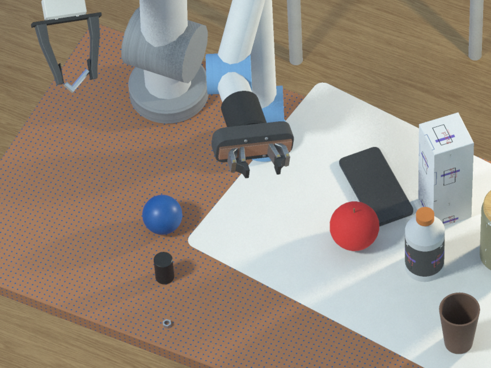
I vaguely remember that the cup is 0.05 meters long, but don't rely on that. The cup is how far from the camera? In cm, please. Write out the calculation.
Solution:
Real size ≈ 10.1 cm
Edges: (450, 351), (463, 292)
Size in the image = sqrt((463 - 450)^2 + (351 - 292)^2) = 60 px
Focal length ≈ 3020 px
Distance from the camera = focal length * real size / size in the image = 3020 * 10.1 / 60 = 508.4 cm
